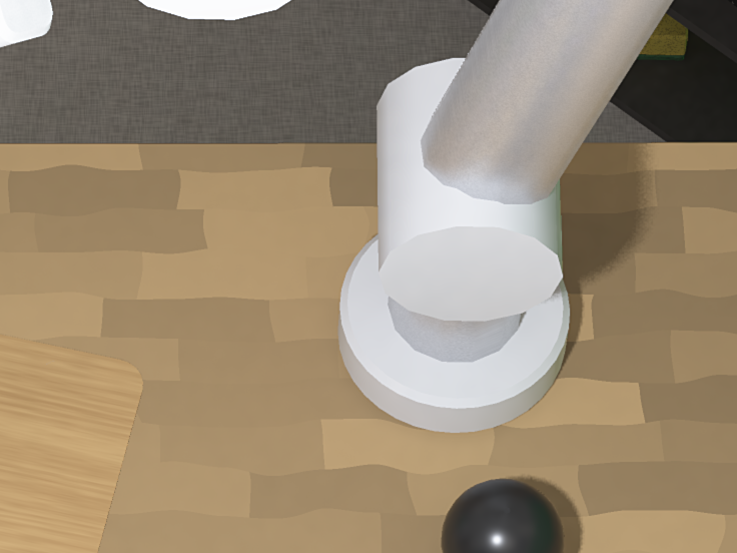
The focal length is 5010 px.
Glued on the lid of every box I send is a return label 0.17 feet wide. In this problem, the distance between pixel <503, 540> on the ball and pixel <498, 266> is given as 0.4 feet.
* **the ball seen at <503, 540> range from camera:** 7.2 feet.
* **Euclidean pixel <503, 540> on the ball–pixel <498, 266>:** 0.4 feet.
